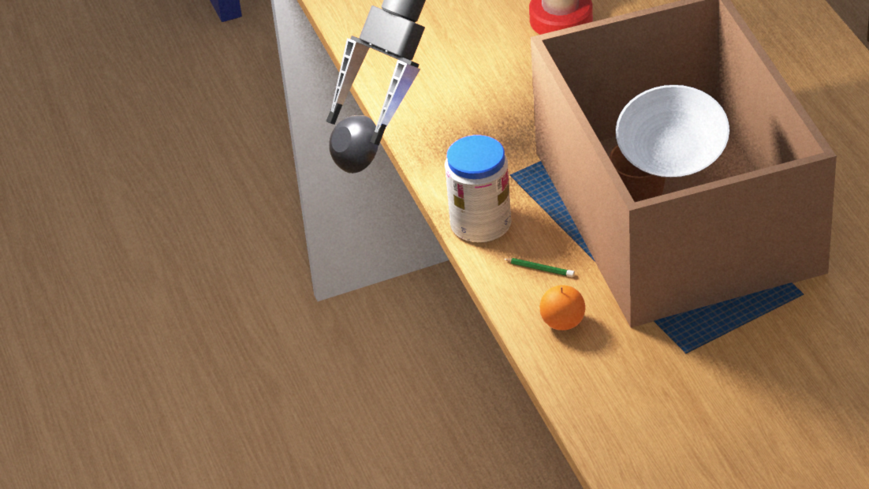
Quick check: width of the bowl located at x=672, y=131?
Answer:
roughly 0.16 meters
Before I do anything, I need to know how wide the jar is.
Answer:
Just about 0.09 meters.
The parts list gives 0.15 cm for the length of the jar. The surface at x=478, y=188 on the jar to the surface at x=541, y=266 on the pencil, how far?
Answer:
Roughly 0.14 meters.
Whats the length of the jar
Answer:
About 0.15 meters, going by the photo. Is 0.15 cm a typo?
